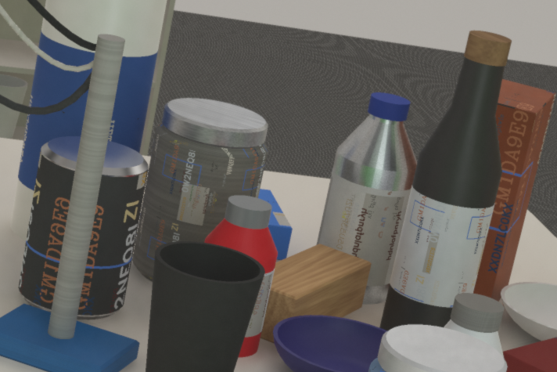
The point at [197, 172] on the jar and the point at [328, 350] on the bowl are 0.16 metres apart.
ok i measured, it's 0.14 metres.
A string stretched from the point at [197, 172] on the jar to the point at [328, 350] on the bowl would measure 0.14 metres.
